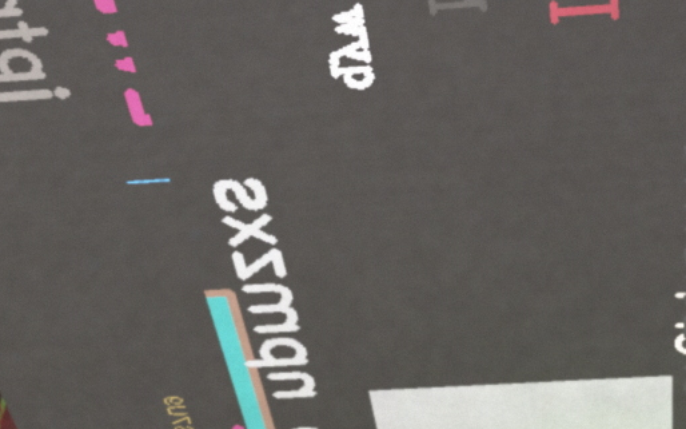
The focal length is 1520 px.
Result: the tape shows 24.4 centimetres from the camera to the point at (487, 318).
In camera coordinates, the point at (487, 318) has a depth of 24.4 centimetres.
